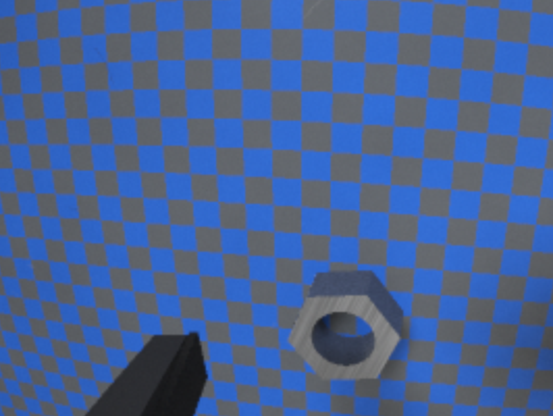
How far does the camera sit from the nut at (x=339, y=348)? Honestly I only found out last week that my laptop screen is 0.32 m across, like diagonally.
about 0.199 m
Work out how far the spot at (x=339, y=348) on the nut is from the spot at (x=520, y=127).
about 0.094 m
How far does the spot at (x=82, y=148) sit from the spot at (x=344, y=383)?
about 0.127 m
